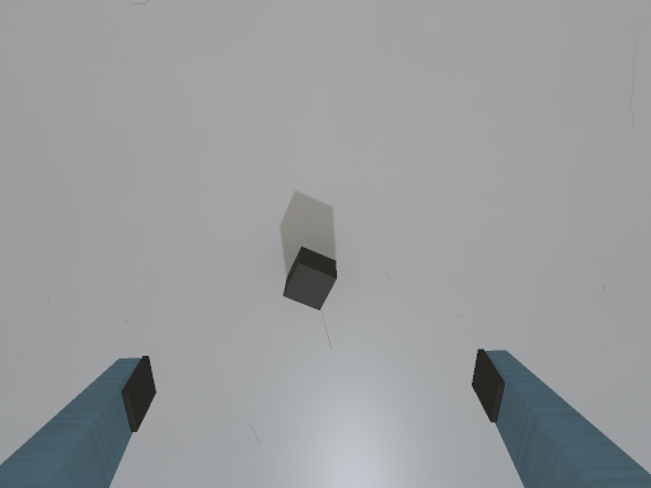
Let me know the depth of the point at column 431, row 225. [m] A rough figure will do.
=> around 0.2m
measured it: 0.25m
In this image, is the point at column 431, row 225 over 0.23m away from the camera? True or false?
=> true
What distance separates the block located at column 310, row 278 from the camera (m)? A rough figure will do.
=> around 0.24m
